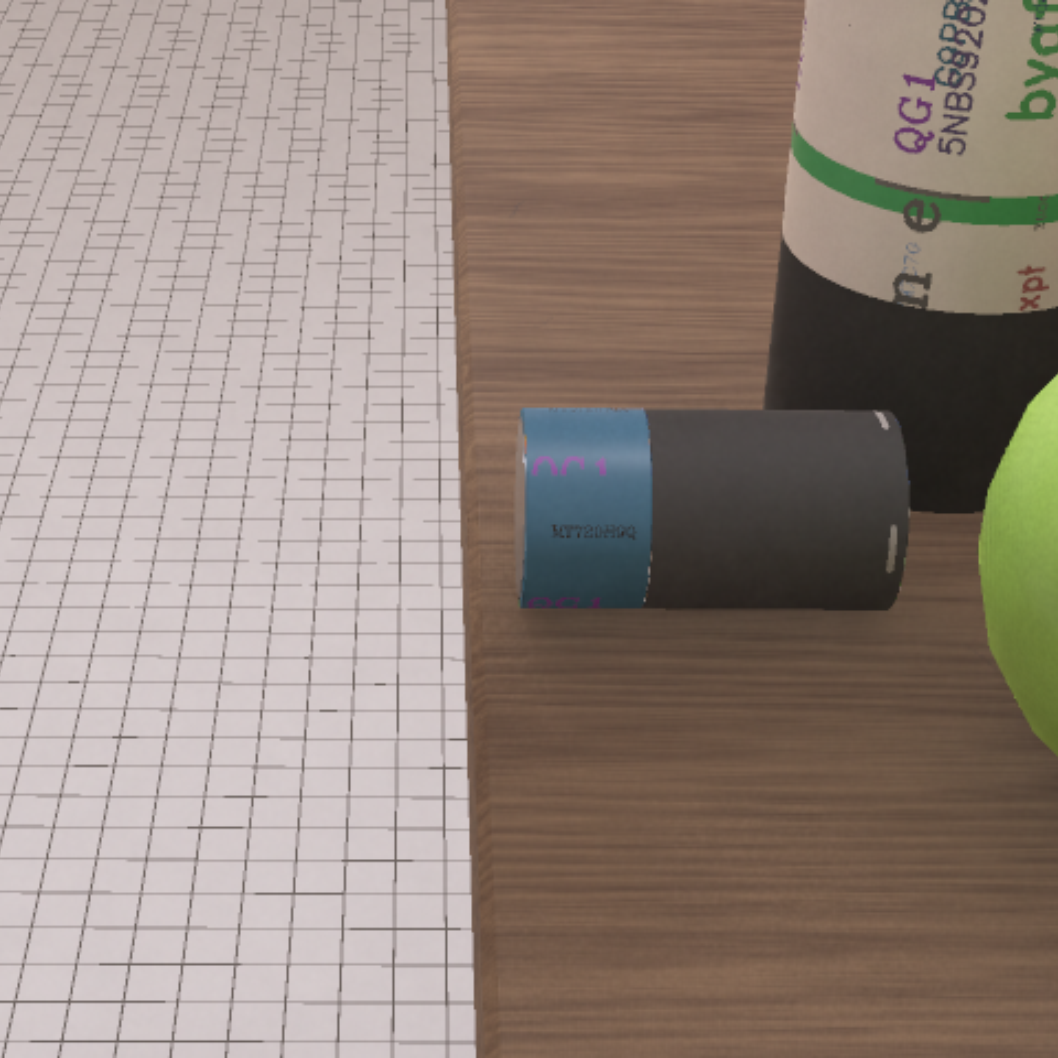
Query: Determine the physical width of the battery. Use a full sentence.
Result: The physical width of the battery comes out to 3.2 centimetres.
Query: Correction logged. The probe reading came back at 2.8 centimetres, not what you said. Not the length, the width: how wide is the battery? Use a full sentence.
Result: The width across the battery works out to 2.8 centimetres.
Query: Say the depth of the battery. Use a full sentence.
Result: The depth of the battery is 30.3 centimetres.
